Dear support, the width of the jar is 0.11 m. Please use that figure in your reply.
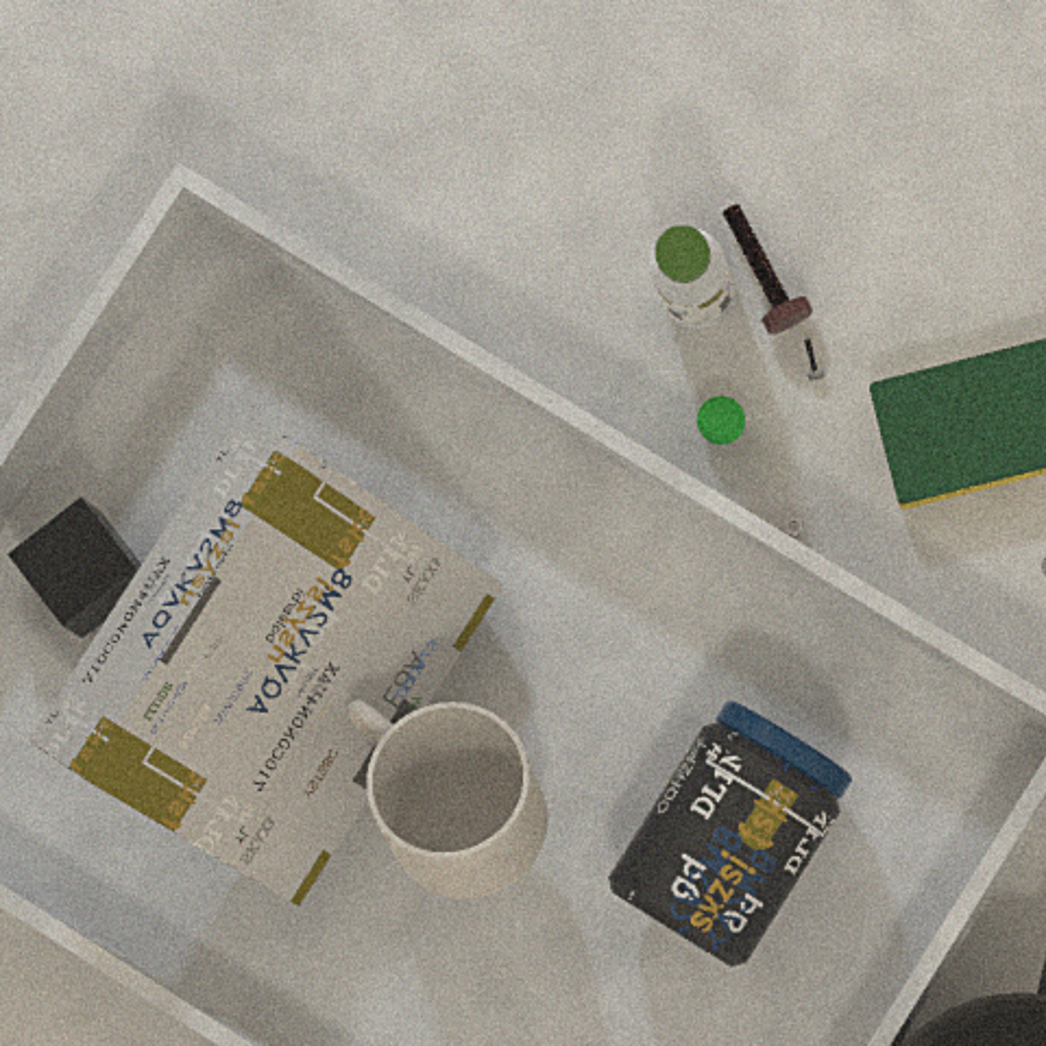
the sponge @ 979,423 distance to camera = 3.18 m
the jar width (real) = 0.11 m
